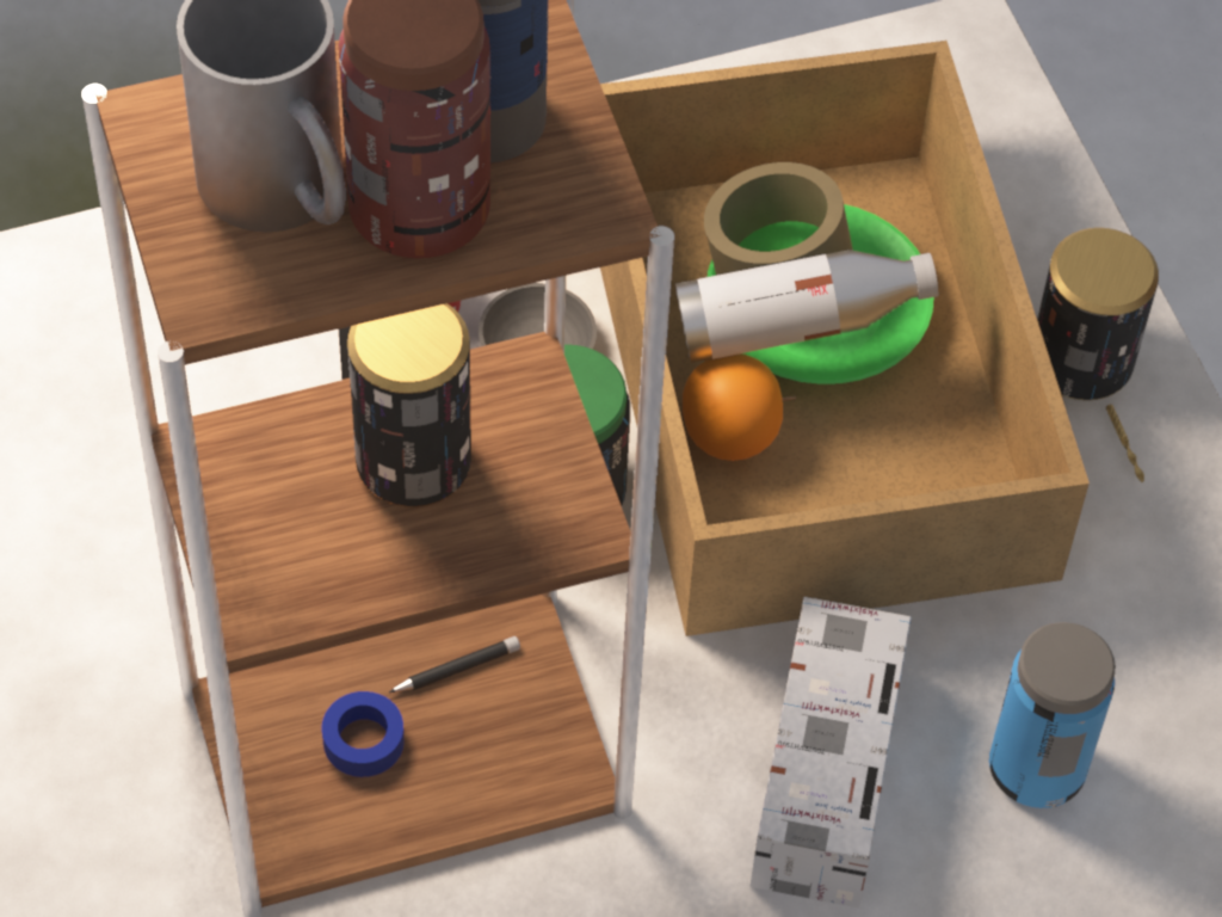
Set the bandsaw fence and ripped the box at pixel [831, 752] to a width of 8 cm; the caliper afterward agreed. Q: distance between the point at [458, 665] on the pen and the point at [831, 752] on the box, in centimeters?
29 cm

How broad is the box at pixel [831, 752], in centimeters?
8 cm

